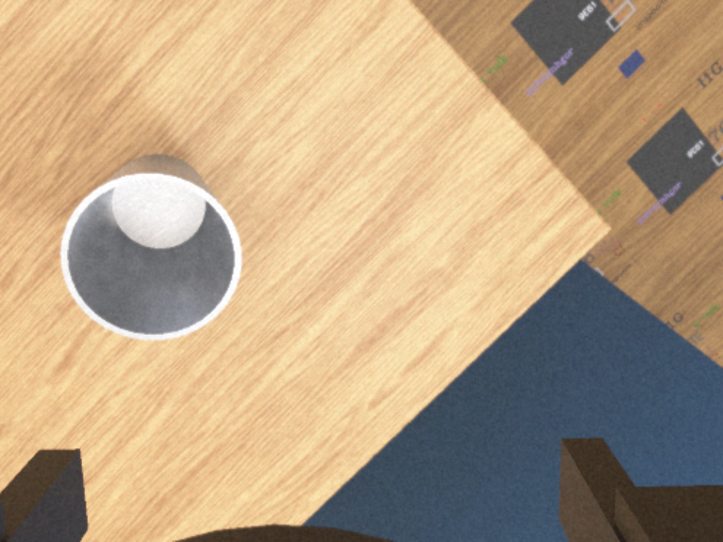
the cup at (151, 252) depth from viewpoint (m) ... 0.56
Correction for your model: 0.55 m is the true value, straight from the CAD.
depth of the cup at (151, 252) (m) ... 0.55
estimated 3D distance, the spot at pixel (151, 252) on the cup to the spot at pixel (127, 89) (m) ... 0.1
